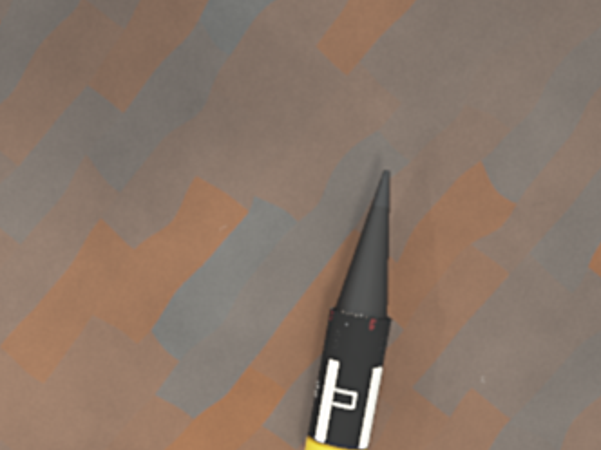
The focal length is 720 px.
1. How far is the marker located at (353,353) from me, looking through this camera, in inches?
8.3 inches
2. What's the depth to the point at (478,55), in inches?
9.3 inches
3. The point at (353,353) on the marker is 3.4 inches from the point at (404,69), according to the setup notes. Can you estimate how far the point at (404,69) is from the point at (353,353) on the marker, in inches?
3.4 inches
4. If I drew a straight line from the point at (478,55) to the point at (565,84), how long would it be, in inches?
1.1 inches
